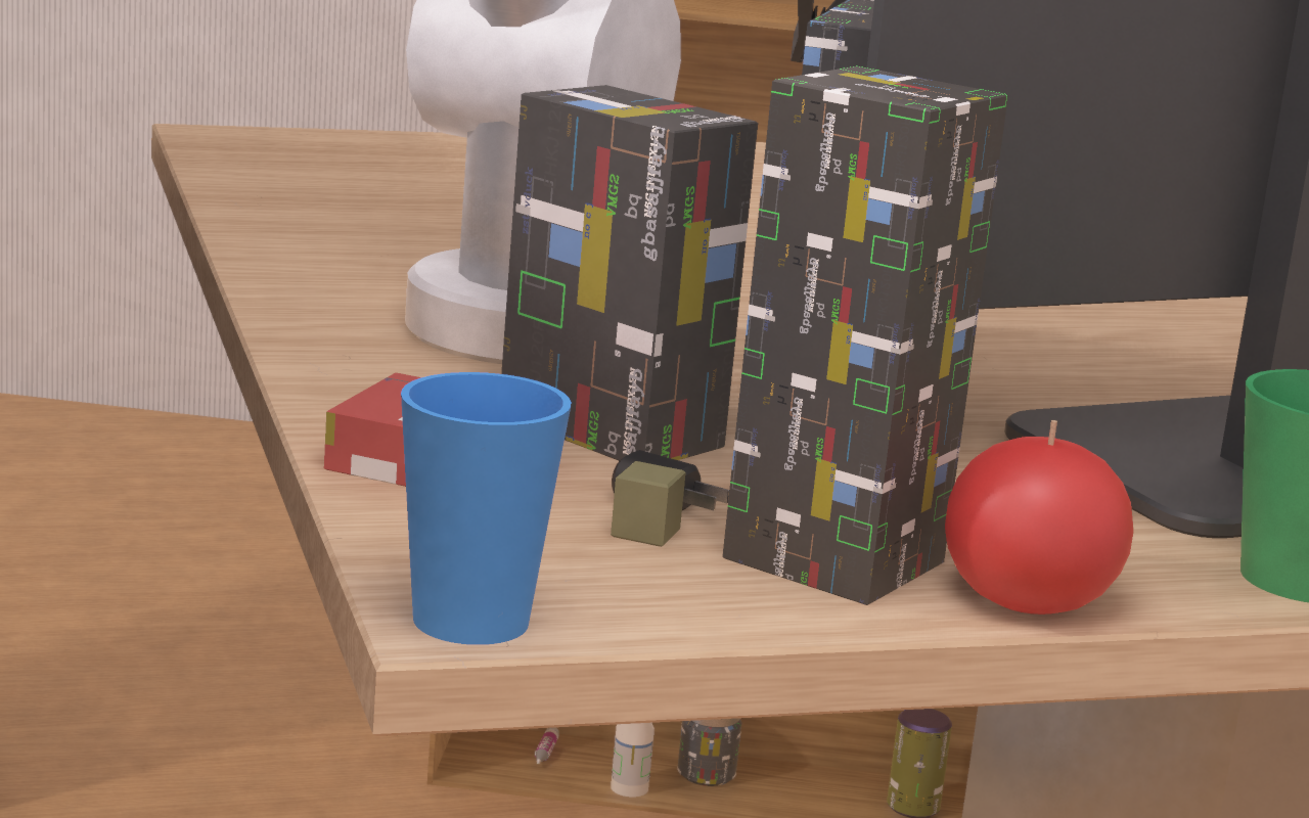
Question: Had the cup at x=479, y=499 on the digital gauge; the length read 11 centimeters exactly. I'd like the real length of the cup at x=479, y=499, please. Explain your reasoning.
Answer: Actual size ≈ 11.0 cm (your figure)
So the length is 11.0 cm.
